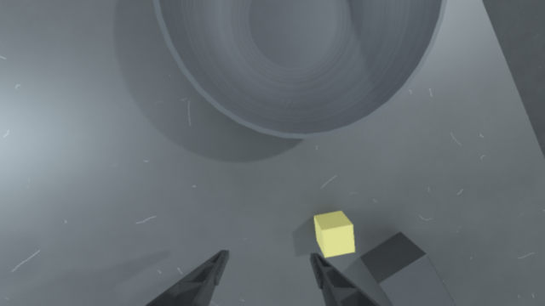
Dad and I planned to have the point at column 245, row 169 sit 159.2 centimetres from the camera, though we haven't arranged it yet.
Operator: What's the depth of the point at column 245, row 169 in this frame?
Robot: about 18.5 centimetres
